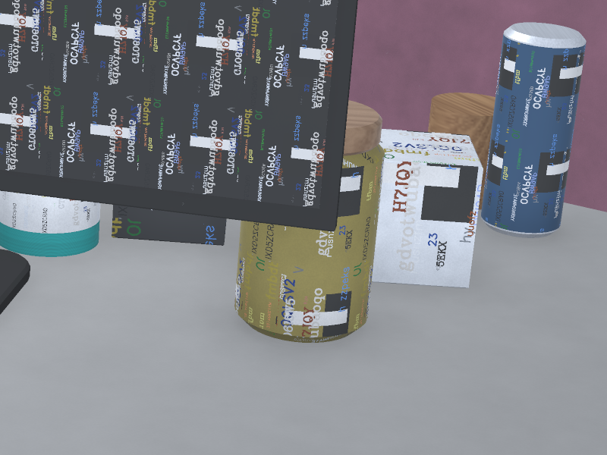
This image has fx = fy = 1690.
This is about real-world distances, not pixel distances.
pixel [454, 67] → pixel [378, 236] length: 61.6 cm
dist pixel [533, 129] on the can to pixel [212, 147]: 29.8 cm
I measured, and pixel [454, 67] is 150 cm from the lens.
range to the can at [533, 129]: 102.1 cm
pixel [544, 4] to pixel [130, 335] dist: 70.3 cm
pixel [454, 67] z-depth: 150 cm
